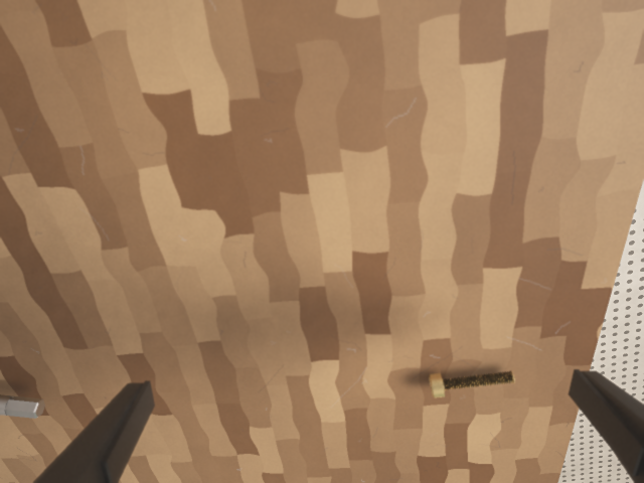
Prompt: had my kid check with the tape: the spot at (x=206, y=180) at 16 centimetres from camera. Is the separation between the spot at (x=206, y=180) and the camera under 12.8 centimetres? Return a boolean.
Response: false

